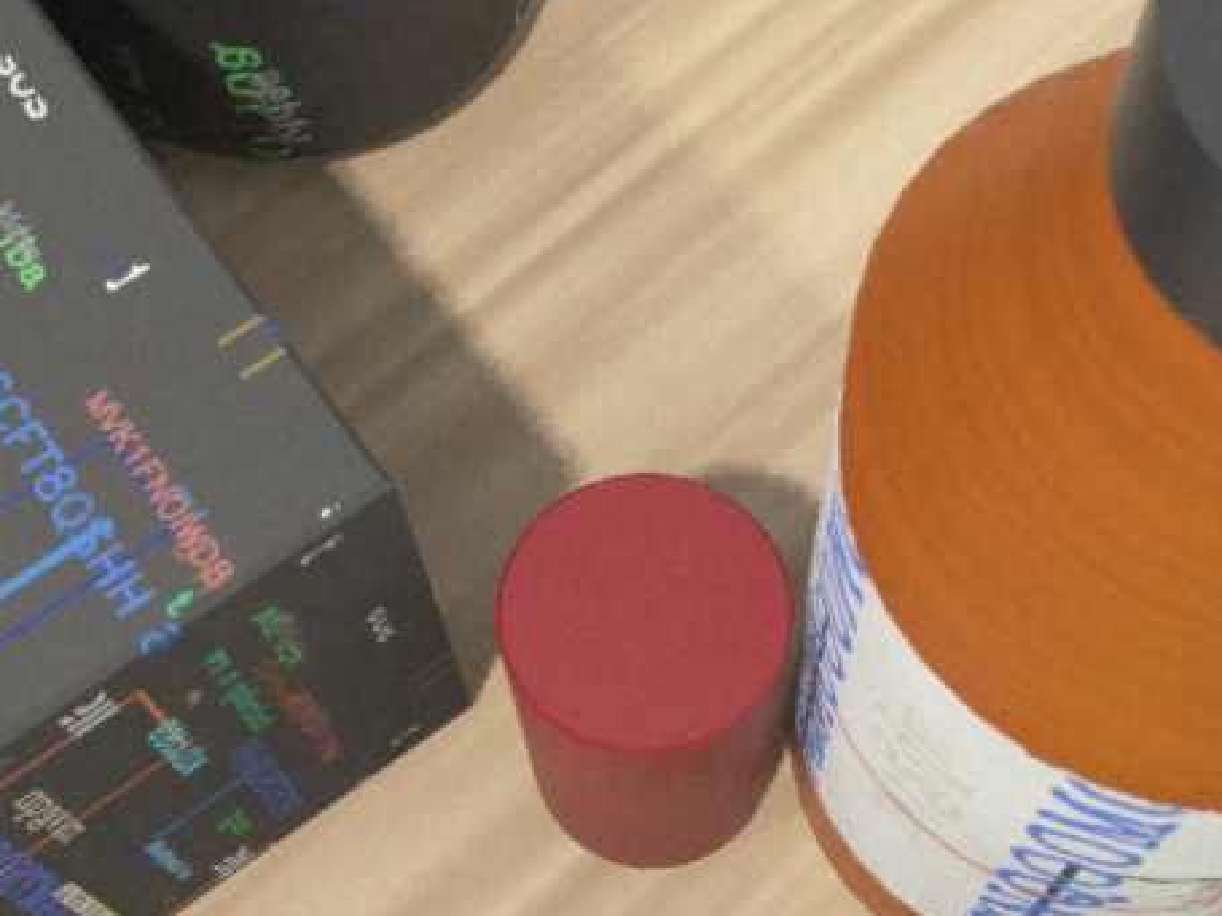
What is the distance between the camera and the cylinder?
The depth is 17.2 centimeters.
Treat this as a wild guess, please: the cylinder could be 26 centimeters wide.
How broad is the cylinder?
It's about 2.5 centimeters across.
